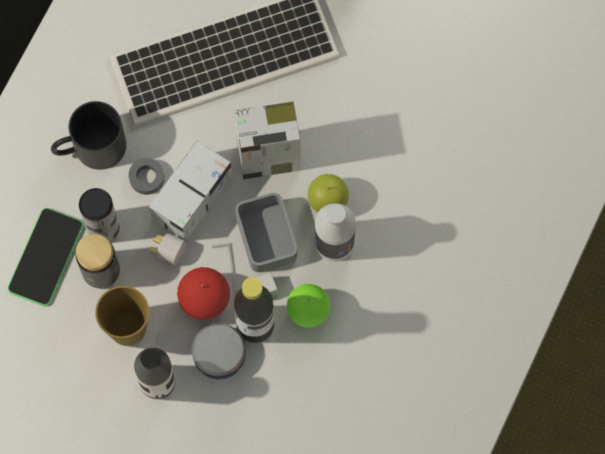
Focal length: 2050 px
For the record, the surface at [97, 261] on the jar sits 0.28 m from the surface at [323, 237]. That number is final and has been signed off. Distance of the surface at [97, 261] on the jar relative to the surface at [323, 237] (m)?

0.28

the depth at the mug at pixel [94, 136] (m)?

2.67

